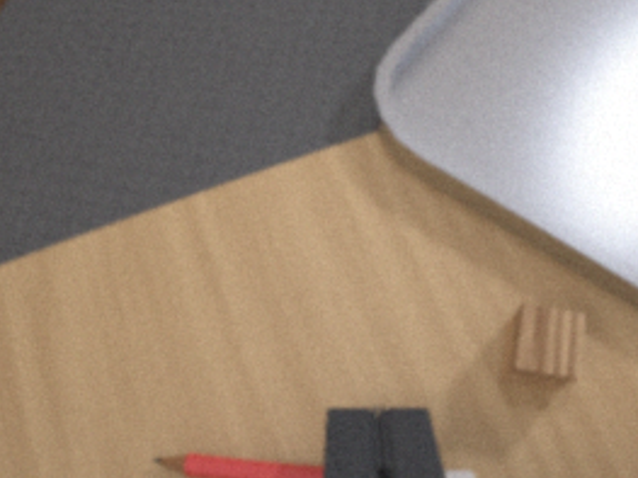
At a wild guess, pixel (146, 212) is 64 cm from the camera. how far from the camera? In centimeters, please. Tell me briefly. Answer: The camera depth at pixel (146, 212) is 20 cm.
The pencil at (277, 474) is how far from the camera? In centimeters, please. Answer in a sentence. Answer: The camera sees the pencil at (277, 474) at a depth of 15.6 cm.
